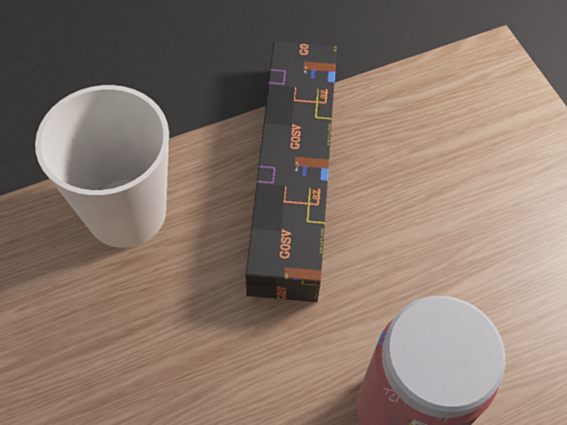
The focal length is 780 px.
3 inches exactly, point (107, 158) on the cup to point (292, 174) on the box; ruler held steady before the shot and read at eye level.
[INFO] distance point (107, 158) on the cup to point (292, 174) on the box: 3 inches
